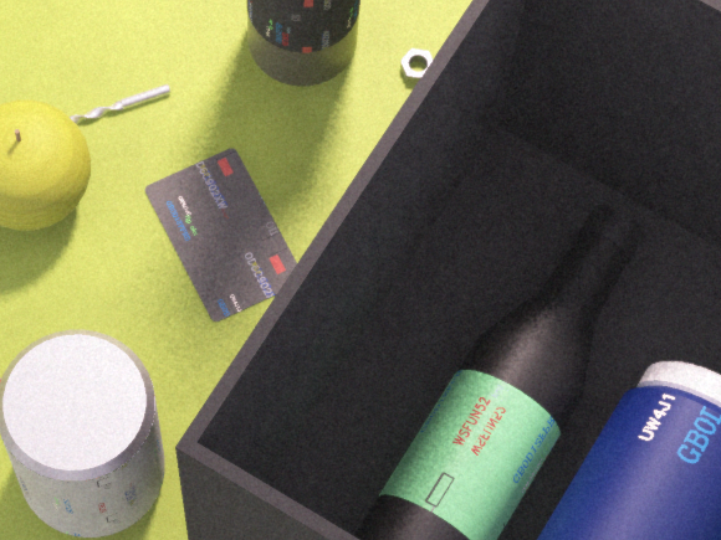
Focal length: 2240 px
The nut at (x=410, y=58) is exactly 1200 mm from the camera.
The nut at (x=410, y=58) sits 1200 mm from the camera.
